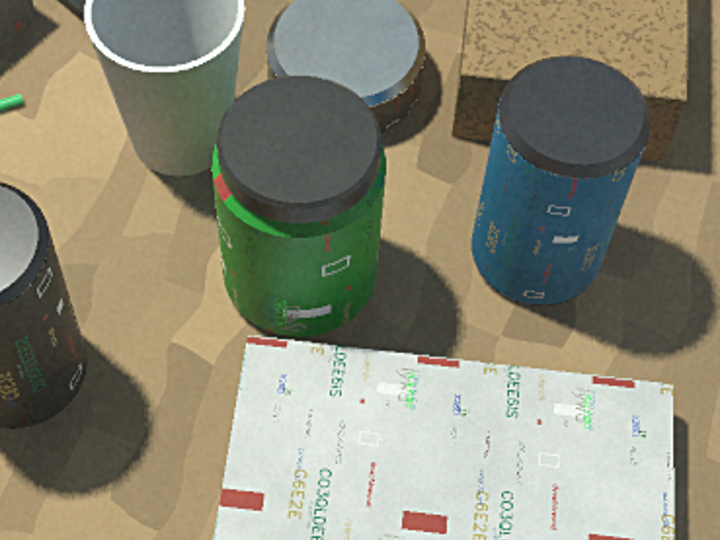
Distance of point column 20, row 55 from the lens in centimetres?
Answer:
75.7
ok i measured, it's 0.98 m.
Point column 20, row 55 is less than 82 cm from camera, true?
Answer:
no
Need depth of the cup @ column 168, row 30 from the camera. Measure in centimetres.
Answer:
90.9
